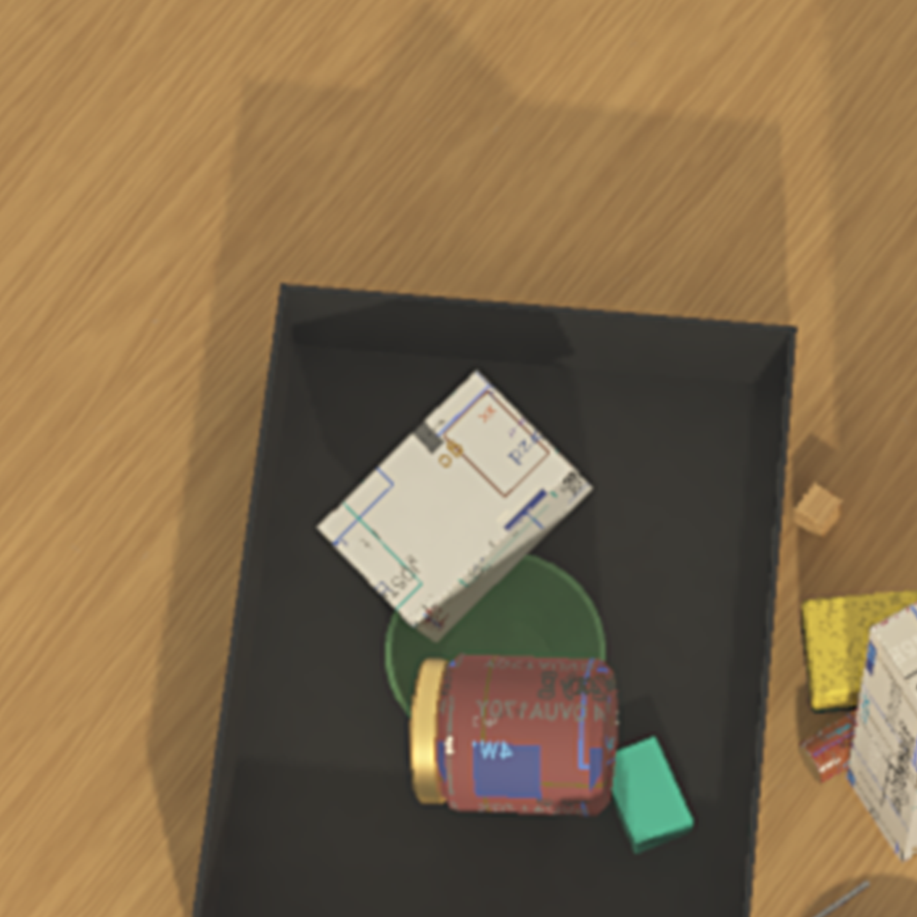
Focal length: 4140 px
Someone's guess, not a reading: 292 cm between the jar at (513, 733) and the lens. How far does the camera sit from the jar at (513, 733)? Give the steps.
Actual size: about 10.8 cm
Edges: (413, 729), (614, 738)
Size in the image = sqrt((614 - 413)^2 + (738 - 729)^2) = 201 px
Depth = focal length * actual size / size in the image = 4140 * 10.8 / 201 = 222.4 cm
